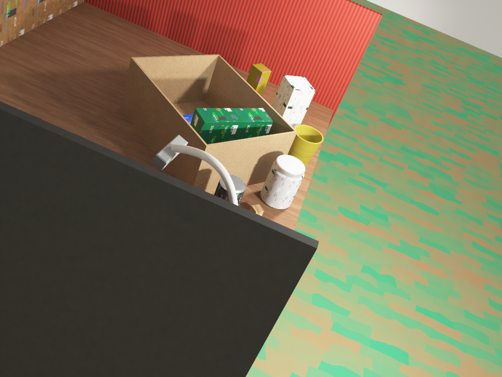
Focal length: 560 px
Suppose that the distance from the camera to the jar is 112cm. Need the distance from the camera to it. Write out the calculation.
Depth ≈ 112.0 cm (your figure)
No estimate is needed, so the answer is 112.0 cm.
